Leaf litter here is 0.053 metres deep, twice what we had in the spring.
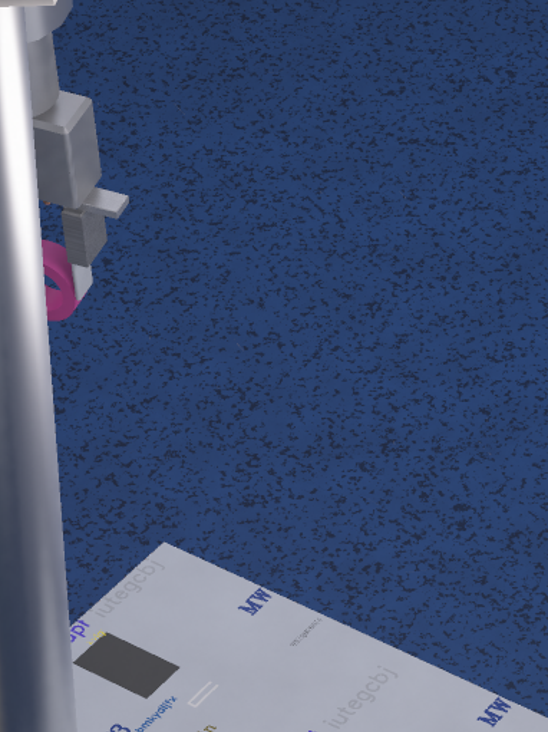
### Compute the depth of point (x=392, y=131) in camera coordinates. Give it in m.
~4.5 metres

